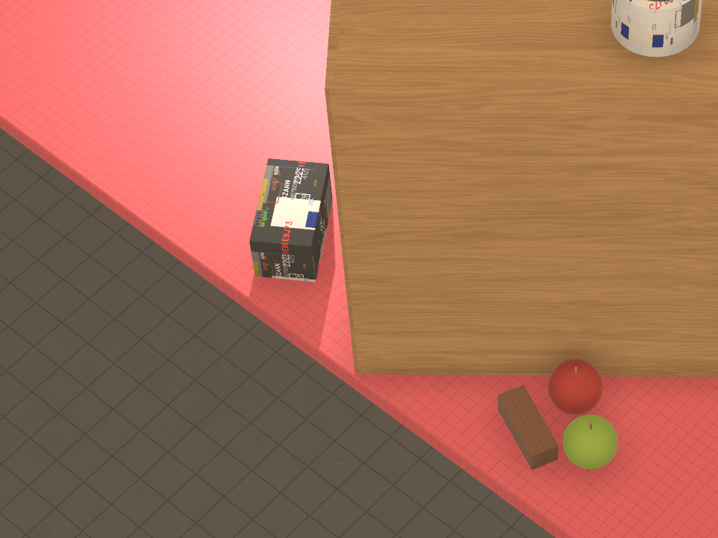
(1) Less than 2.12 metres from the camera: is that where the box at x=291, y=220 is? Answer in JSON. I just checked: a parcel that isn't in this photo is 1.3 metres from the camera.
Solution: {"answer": false}
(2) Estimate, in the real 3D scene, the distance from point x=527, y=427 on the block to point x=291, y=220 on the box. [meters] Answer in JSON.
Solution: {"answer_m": 0.38}
